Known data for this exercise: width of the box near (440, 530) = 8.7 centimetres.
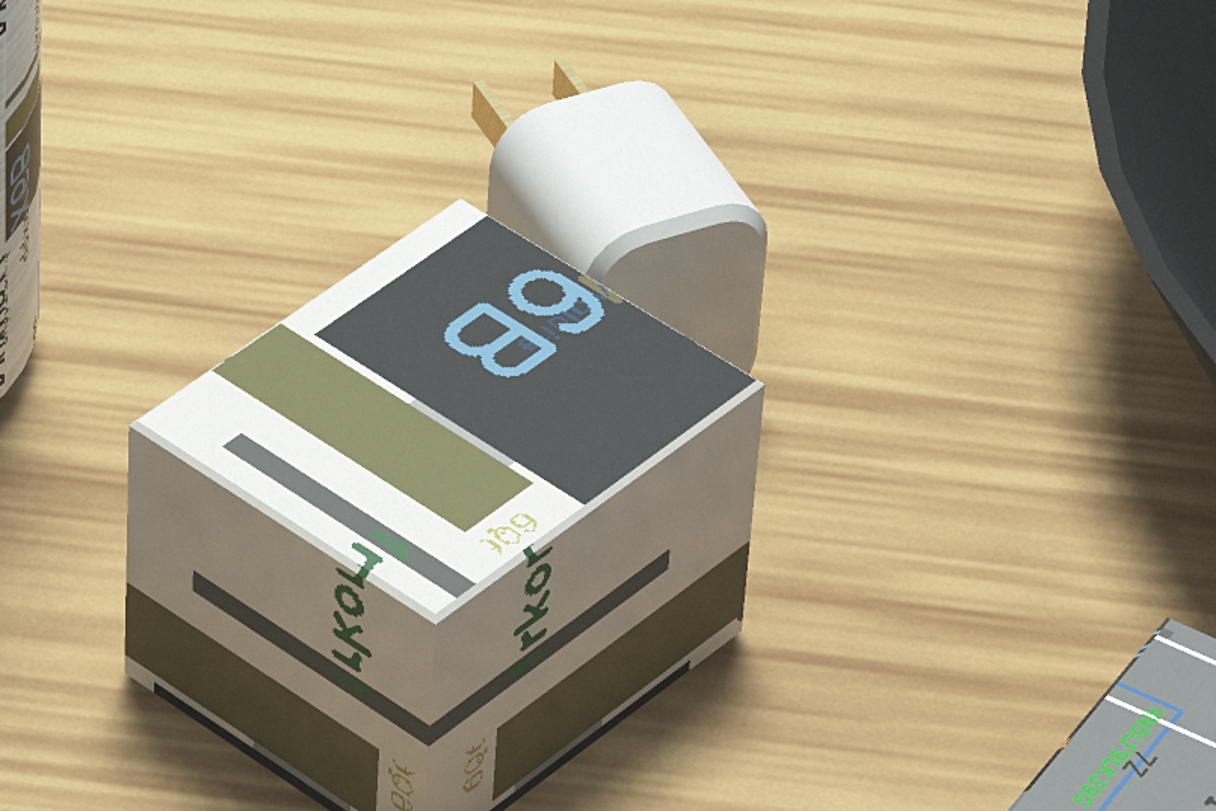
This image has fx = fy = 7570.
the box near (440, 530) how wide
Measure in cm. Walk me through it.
Real span = 8.7 cm (your figure)
Answer: 8.7 cm
